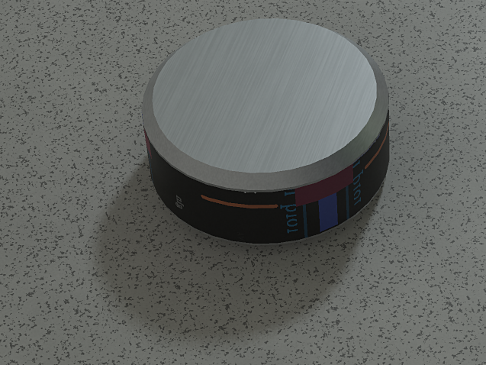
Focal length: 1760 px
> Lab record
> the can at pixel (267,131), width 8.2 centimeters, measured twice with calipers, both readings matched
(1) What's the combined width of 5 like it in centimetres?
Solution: That would be 41 centimeters.
